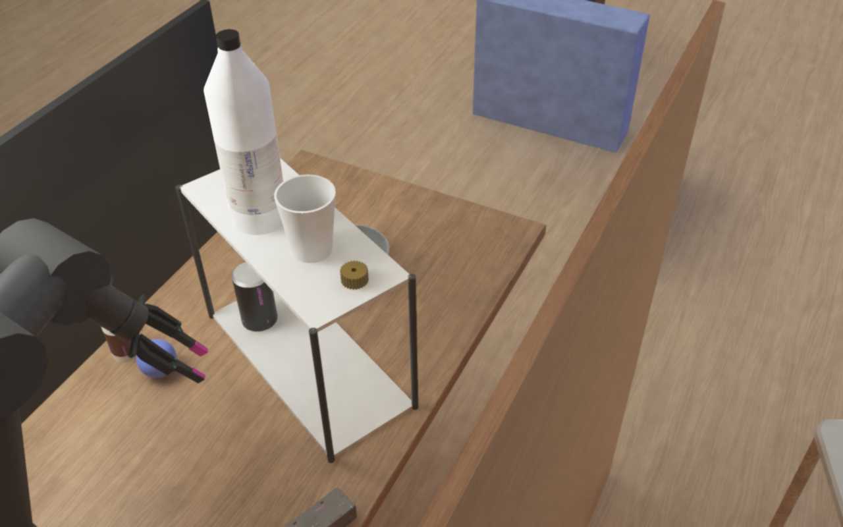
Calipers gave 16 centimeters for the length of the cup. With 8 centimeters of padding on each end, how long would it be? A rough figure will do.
32 centimeters
